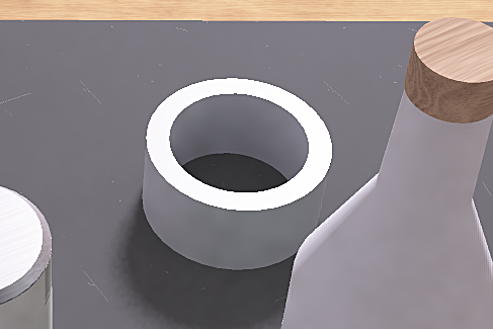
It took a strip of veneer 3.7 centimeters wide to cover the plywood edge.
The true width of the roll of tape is 9.6 centimeters.
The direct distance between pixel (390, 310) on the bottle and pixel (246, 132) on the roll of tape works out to 33.2 centimeters.
